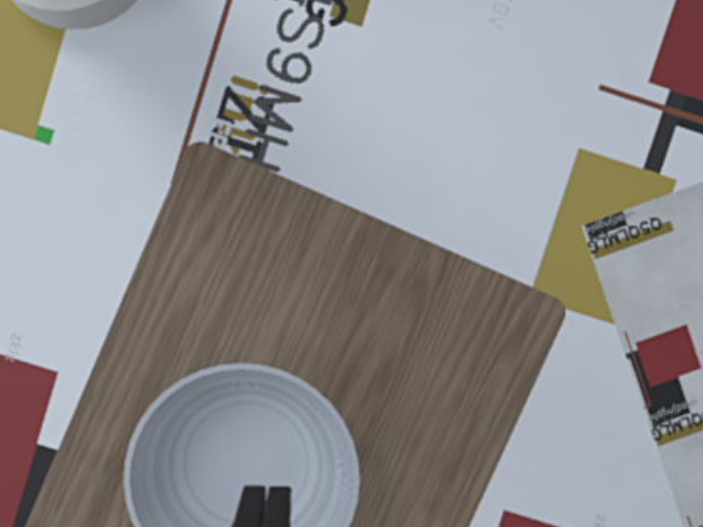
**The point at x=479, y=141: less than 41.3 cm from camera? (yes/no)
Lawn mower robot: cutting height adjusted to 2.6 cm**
Yes.

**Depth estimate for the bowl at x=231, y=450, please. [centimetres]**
24.6

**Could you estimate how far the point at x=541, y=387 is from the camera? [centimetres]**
27.4

